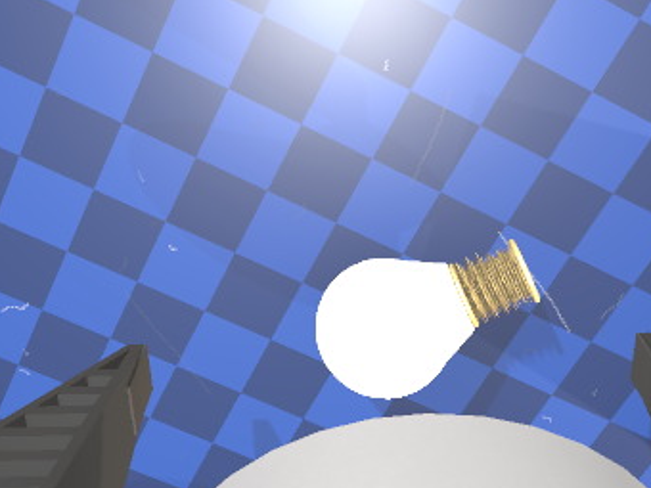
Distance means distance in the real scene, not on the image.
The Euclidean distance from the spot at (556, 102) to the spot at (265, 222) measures 8 centimetres.
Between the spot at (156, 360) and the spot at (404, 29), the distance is 11 centimetres.
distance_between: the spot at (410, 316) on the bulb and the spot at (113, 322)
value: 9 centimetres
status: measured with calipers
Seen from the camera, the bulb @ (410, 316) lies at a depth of 19 centimetres.
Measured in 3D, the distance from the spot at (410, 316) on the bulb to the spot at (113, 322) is 9 centimetres.
